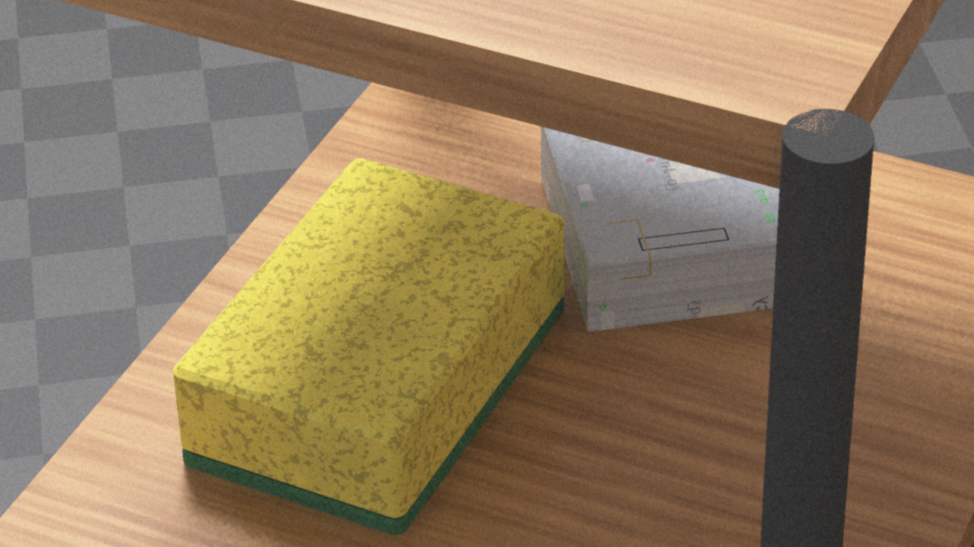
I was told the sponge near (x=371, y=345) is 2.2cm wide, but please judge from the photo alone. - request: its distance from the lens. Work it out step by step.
Real span ≈ 8.2 cm
Opposite edges: (264, 263), (484, 420)
Apparent span = √((484 − 264)² + (420 − 263)²) = 270 px
Focal length ≈ 2870 px
Depth = focal length × real span / apparent span = 2870 × 8.2 / 270 = 87.2 cm
